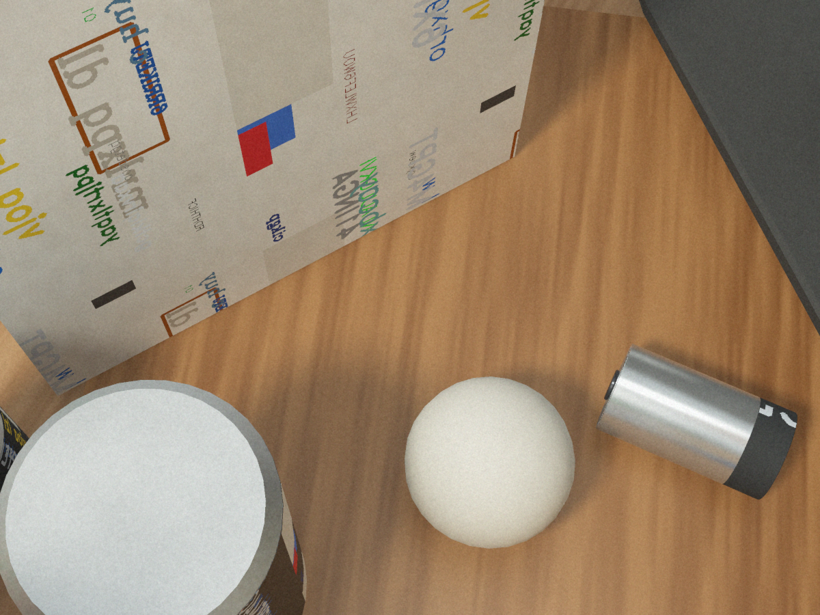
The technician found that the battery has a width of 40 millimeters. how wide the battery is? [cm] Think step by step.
Actual size ≈ 4.0 cm (as stated)
There's nothing to calculate: the width is 4.0 cm.
